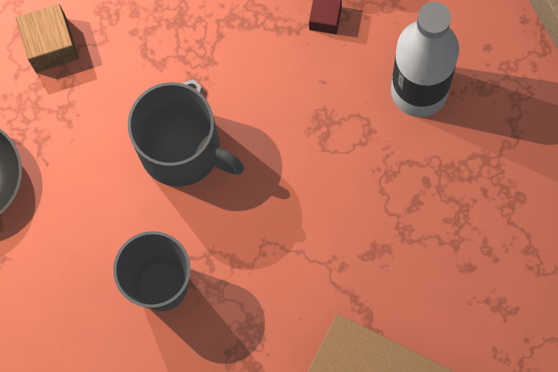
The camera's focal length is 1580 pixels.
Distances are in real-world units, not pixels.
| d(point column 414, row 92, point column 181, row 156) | 25 centimetres. |
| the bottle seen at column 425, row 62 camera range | 149 centimetres. |
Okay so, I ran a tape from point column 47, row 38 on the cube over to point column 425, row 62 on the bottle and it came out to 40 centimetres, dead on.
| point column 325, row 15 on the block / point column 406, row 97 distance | 13 centimetres. |
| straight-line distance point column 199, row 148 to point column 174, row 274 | 13 centimetres. |
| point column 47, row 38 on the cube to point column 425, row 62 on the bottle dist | 40 centimetres. |
